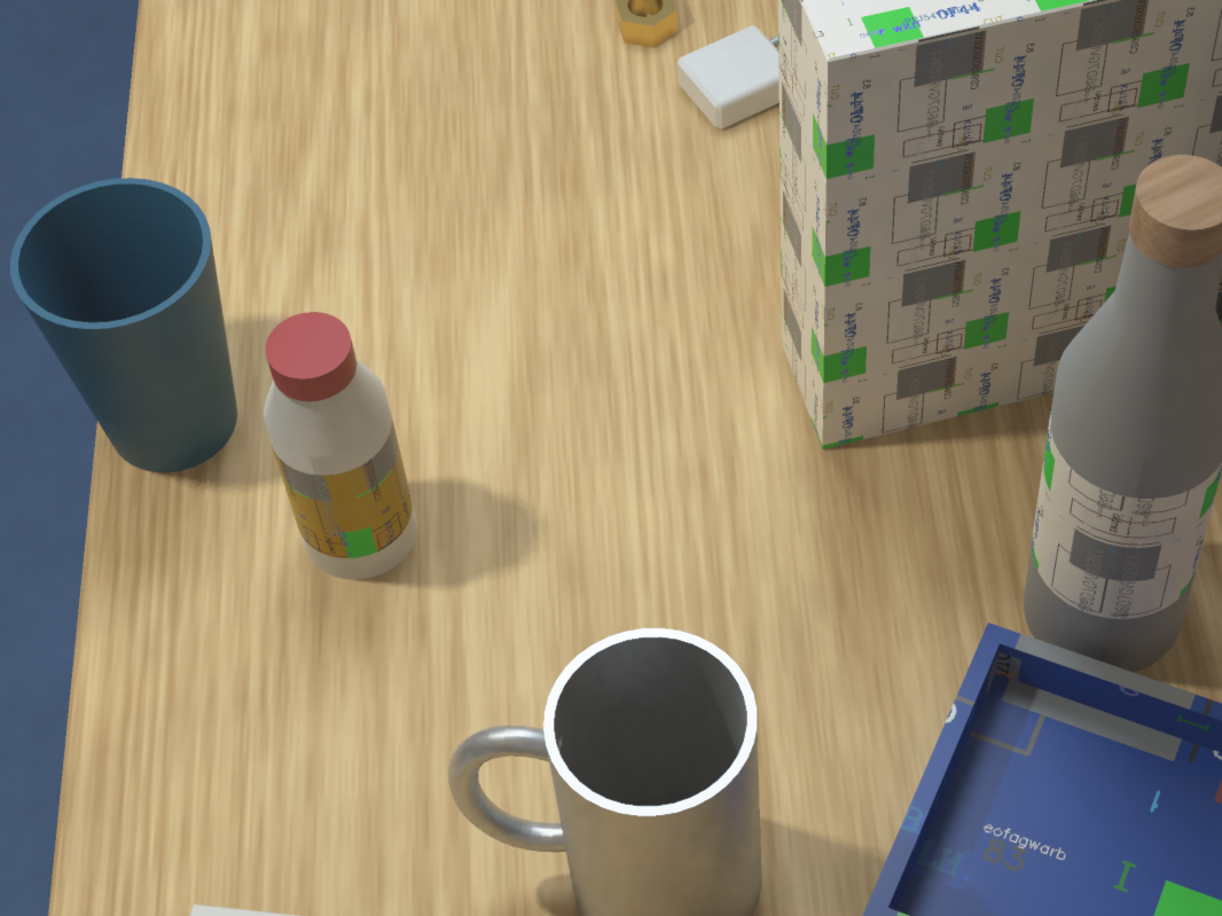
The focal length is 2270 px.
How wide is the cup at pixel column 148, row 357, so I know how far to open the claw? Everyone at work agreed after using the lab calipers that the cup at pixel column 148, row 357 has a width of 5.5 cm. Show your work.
Actual size = 5.5 cm (your figure)
So the width is 5.5 cm.
